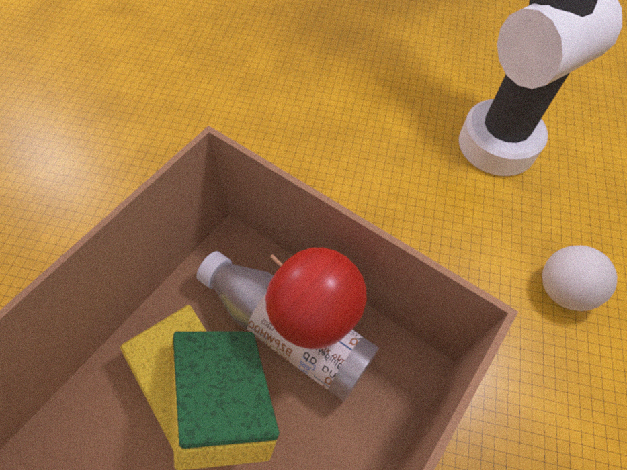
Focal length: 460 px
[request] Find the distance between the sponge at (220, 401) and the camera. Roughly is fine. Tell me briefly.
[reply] Its depth is about 12 inches.
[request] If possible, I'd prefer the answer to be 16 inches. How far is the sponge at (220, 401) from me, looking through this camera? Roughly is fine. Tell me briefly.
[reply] It's roughly 12 inches from the lens.
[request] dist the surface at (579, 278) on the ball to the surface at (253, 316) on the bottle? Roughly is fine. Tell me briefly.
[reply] About 11 inches, straight-line.
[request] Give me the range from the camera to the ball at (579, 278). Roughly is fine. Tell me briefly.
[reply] 15 inches from the camera.
